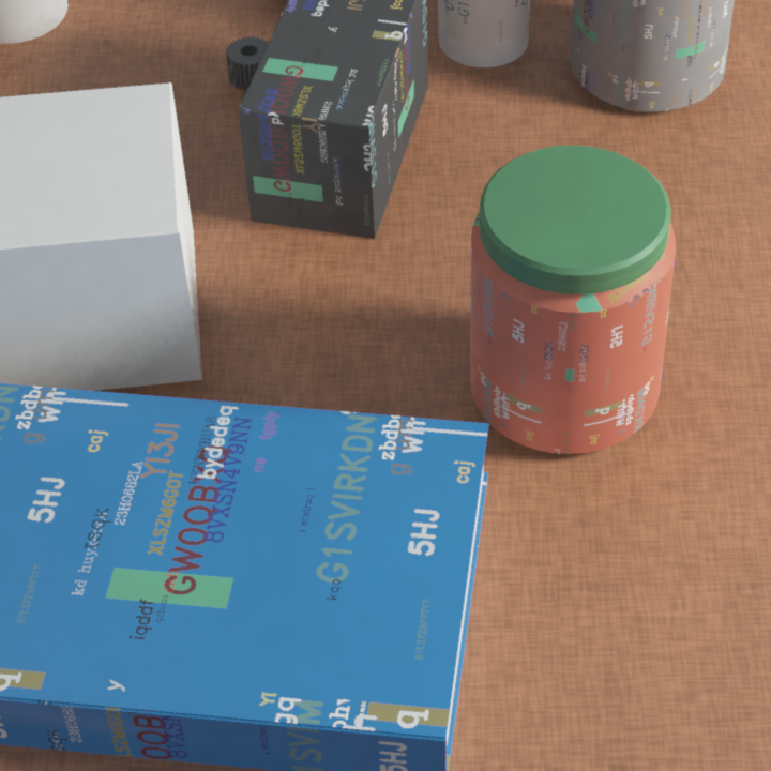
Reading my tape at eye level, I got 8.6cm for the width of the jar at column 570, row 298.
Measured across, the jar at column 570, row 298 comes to 8.6cm.
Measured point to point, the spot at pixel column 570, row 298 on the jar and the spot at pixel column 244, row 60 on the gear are 32.2cm apart.
